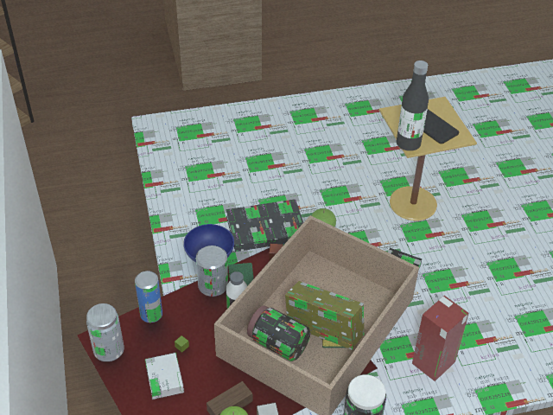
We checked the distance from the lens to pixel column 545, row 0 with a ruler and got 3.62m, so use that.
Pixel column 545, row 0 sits 3.62m from the camera.
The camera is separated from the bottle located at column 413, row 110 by 1.73m.
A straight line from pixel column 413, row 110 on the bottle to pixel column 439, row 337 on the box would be 0.45m long.
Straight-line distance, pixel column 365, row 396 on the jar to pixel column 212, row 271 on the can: 0.42m.
